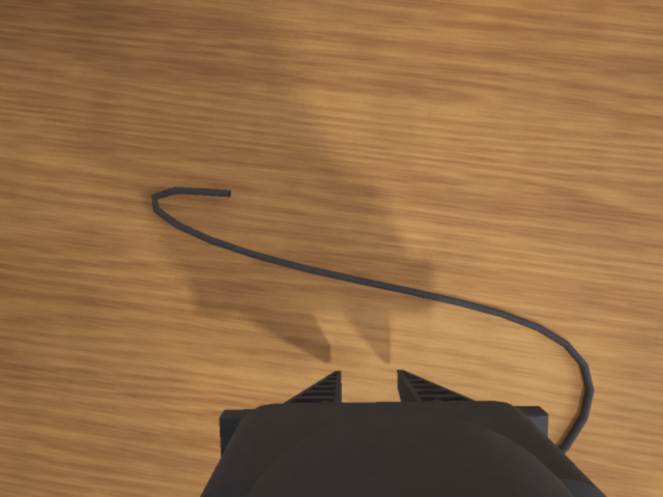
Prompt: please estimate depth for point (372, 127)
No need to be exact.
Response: 16 centimeters

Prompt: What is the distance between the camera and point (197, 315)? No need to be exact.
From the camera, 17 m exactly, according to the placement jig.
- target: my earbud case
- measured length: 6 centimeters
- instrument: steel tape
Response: I think there's been a mix-up: it looks like 17 centimeters, not 17 m.

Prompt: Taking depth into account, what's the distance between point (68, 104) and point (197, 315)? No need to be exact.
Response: 12 centimeters

